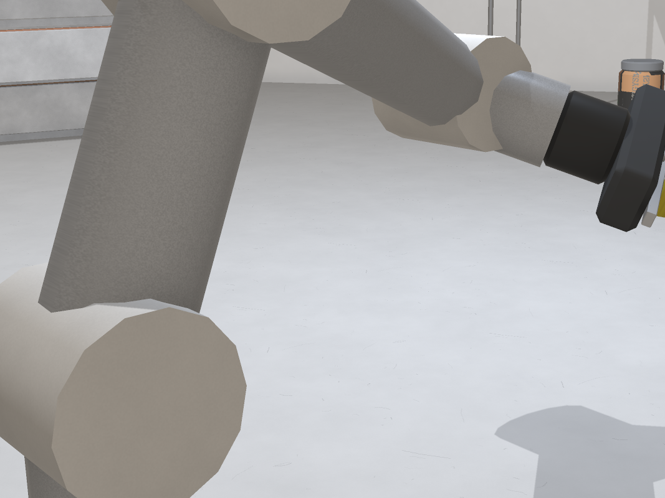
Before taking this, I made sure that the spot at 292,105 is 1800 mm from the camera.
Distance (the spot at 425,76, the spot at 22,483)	270 mm
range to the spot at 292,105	1800 mm
